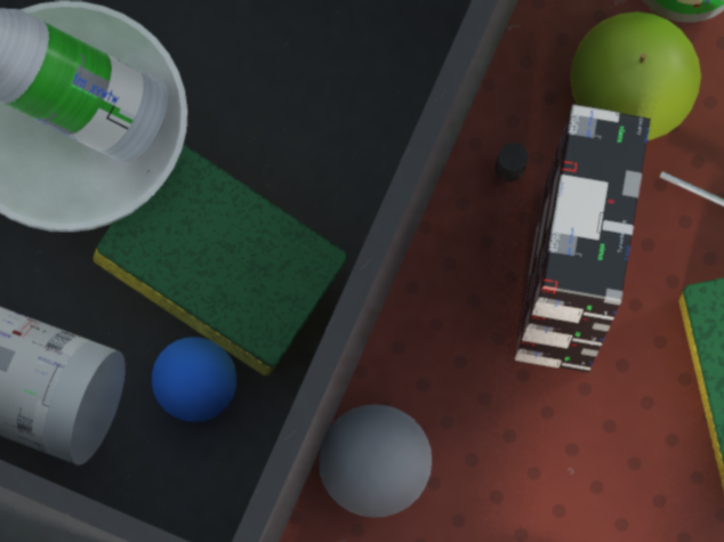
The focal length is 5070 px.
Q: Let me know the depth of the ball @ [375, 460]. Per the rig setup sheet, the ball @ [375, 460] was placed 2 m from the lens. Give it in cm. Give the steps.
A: Depth = 200.0 cm (as stated)
So the depth is 200.0 cm.
